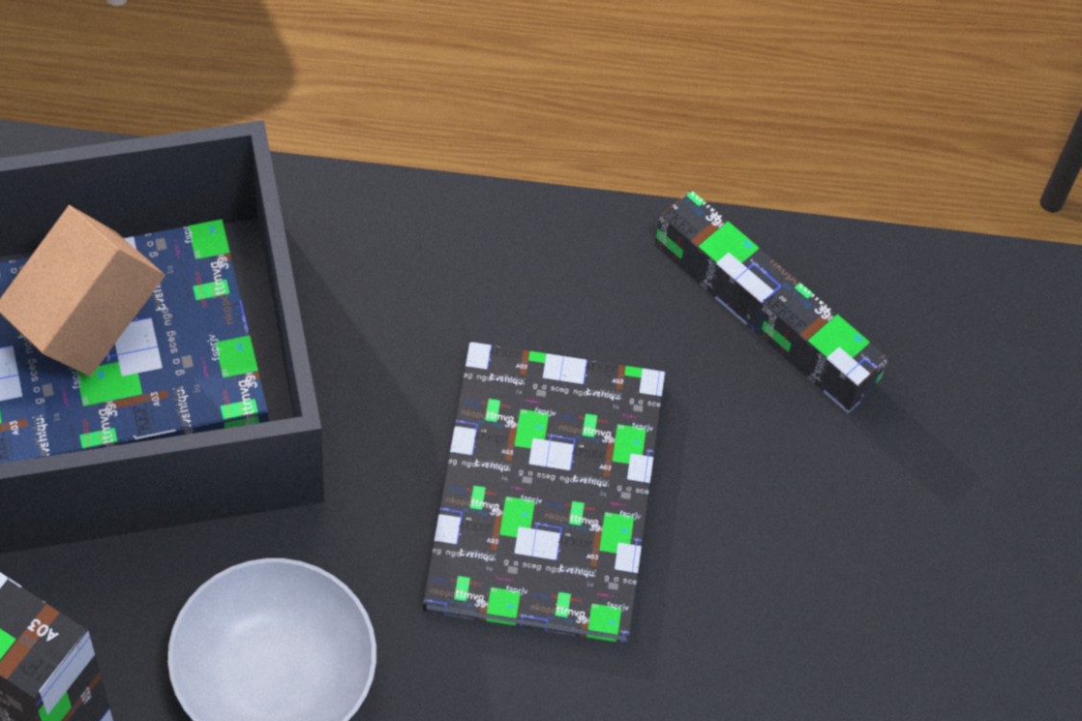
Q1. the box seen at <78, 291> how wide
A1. 8 centimeters

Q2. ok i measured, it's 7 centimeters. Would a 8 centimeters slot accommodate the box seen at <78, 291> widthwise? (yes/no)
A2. Yes

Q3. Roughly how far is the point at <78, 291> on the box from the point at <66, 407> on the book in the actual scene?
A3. 8 centimeters

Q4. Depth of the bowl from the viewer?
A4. 142 centimeters

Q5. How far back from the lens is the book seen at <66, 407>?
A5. 146 centimeters

